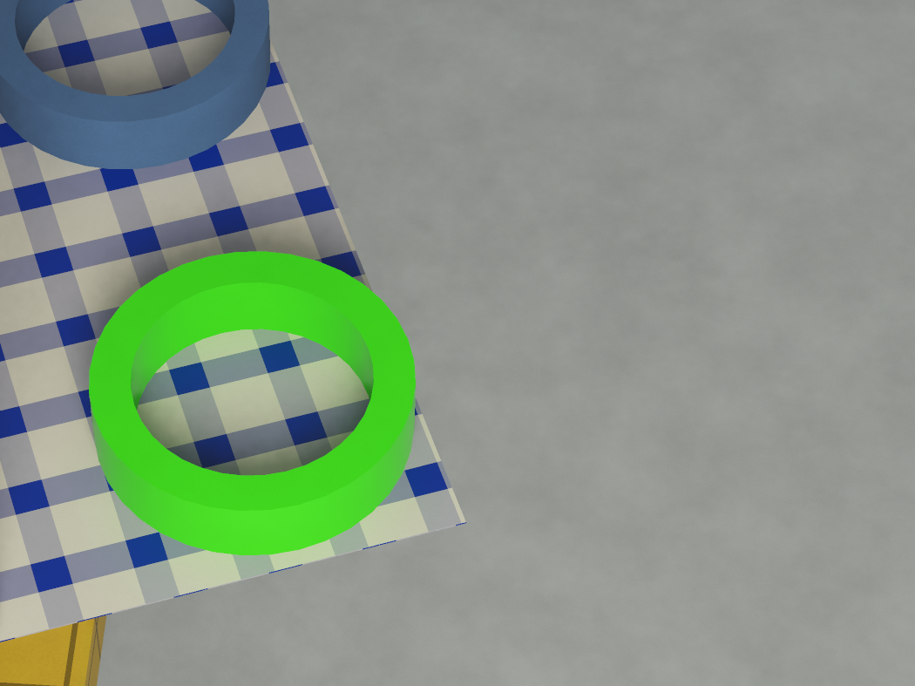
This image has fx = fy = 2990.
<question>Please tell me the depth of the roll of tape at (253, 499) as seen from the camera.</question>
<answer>About 0.905 m</answer>
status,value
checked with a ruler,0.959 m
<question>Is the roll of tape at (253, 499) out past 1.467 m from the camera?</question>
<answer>No</answer>
